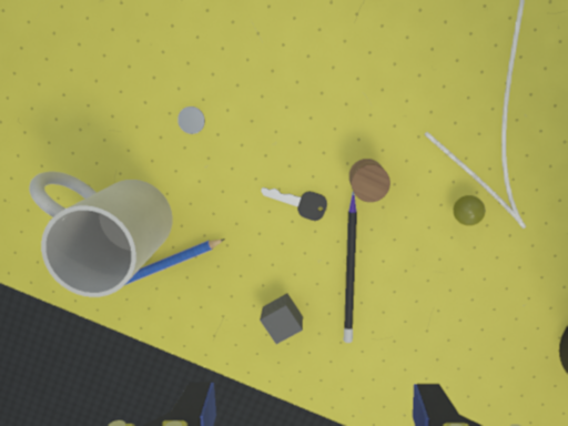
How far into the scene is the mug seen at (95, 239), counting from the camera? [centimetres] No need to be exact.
The mug seen at (95, 239) sits about 42 cm away.
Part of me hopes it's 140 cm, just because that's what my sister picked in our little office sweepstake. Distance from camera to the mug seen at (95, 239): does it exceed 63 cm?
No
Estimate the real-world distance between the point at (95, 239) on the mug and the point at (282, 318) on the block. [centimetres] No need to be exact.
It's about 17 cm.
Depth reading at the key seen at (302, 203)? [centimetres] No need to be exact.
43 cm from the camera.
